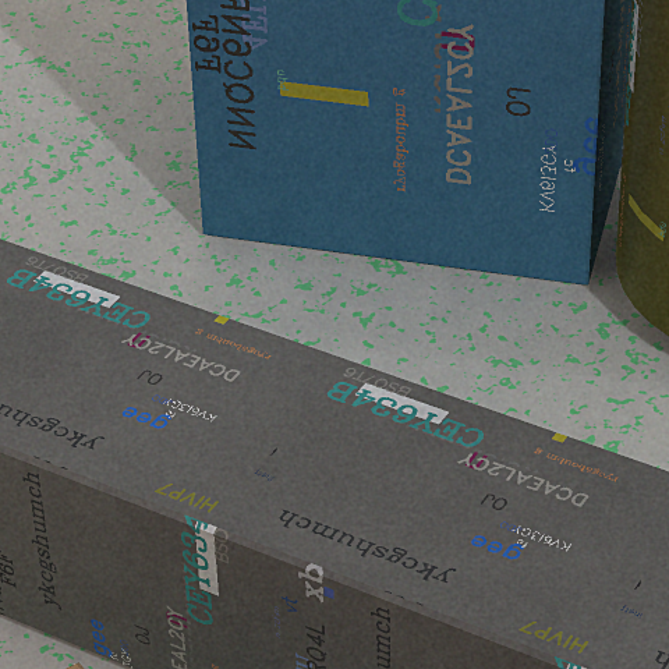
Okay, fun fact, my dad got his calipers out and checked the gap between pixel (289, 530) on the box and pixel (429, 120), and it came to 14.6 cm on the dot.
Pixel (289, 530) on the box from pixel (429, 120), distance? 14.6 cm
